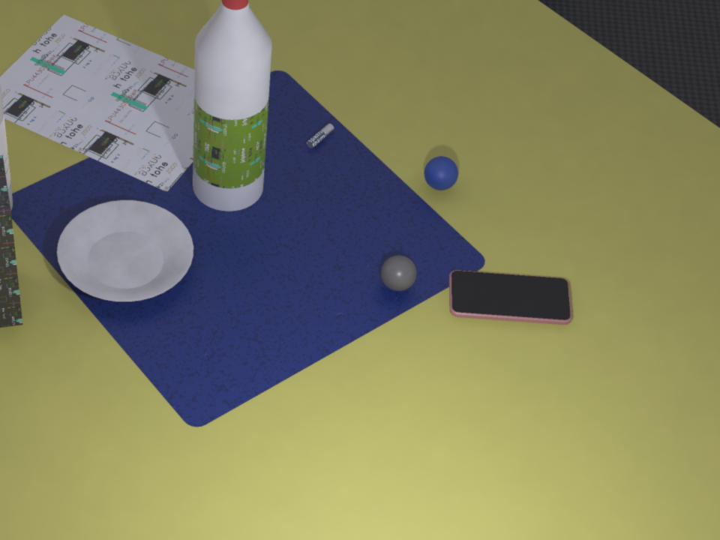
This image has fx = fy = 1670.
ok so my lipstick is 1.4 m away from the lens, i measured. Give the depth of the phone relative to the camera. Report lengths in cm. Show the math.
True span ≈ 14.2 cm
Edges: (449, 293), (570, 301)
Span in the image = √((570 − 449)² + (301 − 293)²) = 121 px
Distance = focal length × true span ÷ span in the image = 1670 × 14.2 ÷ 121 = 196.0 cm
